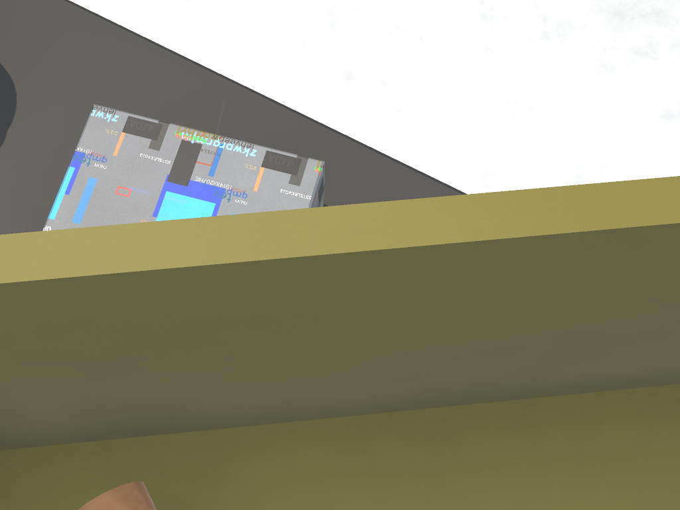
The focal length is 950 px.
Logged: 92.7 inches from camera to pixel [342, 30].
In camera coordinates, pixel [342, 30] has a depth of 92.7 inches.
